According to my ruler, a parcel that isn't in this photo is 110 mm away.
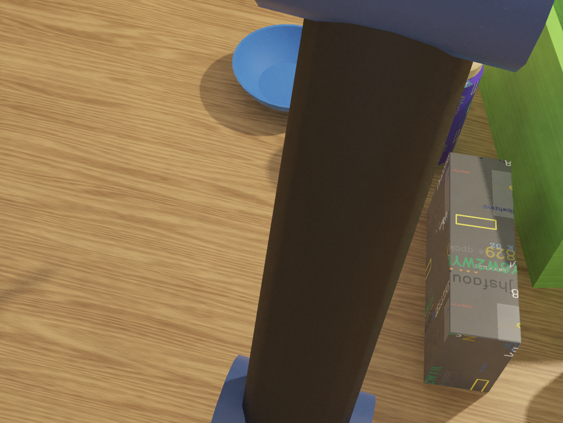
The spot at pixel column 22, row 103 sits 893 mm from the camera.
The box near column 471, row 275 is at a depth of 694 mm.
